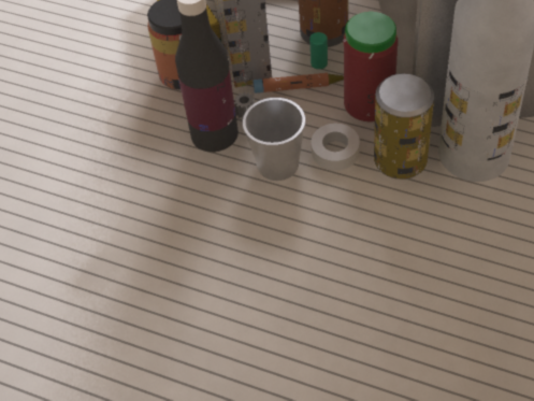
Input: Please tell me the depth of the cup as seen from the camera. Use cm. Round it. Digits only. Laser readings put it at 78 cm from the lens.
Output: 78
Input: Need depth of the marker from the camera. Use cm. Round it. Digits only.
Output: 84
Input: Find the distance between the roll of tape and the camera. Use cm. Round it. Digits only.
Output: 77
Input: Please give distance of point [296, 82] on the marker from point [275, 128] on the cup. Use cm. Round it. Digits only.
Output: 8
